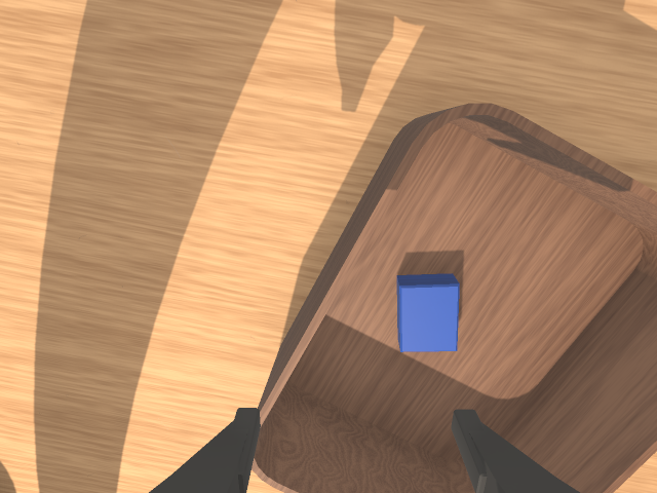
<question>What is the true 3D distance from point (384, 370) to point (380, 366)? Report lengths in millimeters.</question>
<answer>about 4 millimetres</answer>
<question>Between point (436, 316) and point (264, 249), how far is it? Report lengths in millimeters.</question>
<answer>about 111 millimetres</answer>
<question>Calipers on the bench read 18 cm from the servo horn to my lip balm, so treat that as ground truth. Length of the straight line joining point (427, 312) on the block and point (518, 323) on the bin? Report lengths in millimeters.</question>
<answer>about 64 millimetres</answer>
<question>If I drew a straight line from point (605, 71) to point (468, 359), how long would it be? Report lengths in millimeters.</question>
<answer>about 177 millimetres</answer>
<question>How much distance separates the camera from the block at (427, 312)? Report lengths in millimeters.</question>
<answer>about 215 millimetres</answer>
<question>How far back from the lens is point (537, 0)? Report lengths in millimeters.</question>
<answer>about 185 millimetres</answer>
